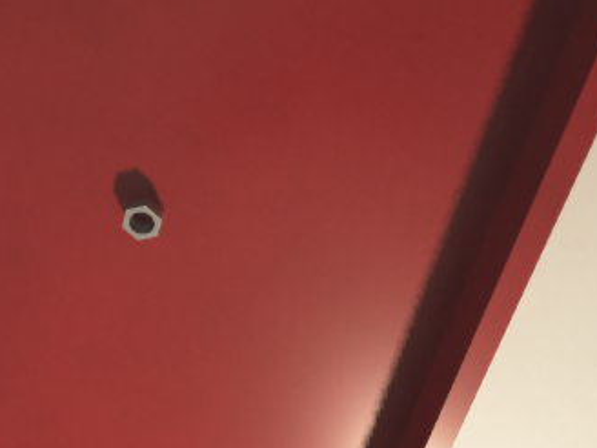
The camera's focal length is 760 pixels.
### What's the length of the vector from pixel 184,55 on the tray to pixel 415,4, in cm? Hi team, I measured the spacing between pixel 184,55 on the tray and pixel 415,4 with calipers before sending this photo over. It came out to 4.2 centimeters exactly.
4.2 centimeters

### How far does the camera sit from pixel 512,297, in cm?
14.7 centimeters

